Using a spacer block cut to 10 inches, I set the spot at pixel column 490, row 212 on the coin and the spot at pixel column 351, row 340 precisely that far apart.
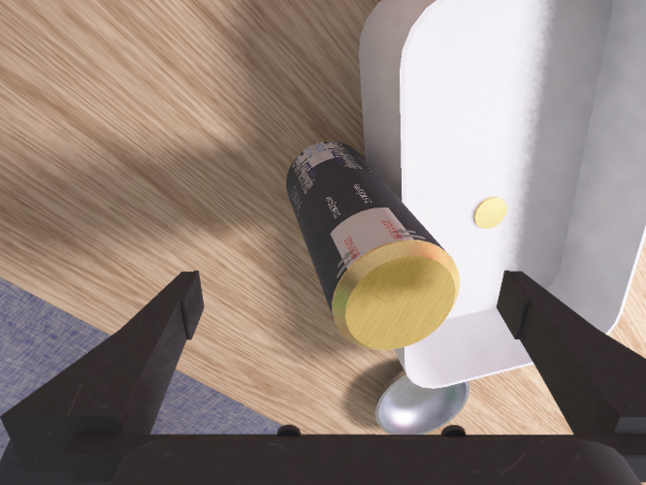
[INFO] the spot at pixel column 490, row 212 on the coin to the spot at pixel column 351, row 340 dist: 10 inches
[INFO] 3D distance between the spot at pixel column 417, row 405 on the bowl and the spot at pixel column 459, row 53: 16.1 inches
